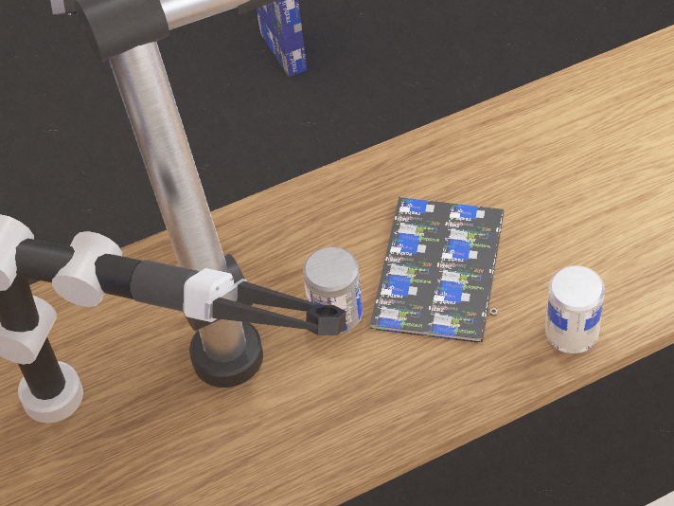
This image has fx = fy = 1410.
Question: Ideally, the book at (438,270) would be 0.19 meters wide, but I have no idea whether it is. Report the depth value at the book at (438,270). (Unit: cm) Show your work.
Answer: Actual size ≈ 15.7 cm
Edge pixels: (384, 260), (492, 278)
Size in pixels = √((492 − 384)² + (278 − 260)²) = 109 px
Depth = focal length × actual size ÷ size in pixels = 1410 × 15.7 ÷ 109 = 203.1 cm
